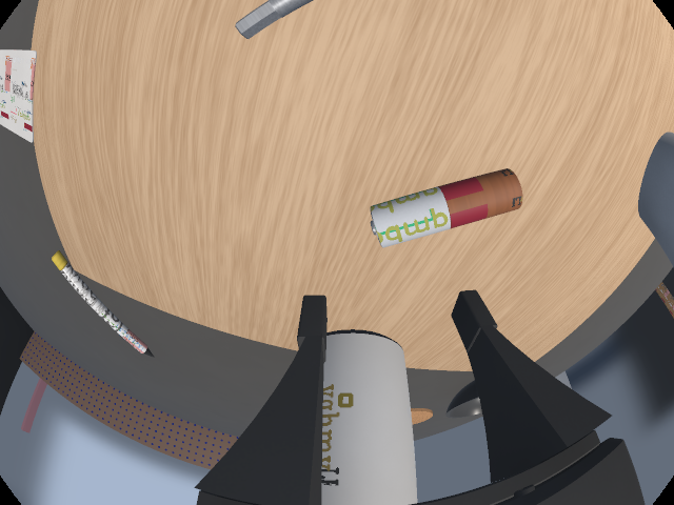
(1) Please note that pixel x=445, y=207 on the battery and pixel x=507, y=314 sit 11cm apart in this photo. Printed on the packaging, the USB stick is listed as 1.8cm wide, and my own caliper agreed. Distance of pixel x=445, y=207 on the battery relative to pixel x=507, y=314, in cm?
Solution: 11cm
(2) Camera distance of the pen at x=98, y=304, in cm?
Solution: approx. 14.3cm
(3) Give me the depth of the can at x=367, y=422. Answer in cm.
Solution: approx. 9.6cm
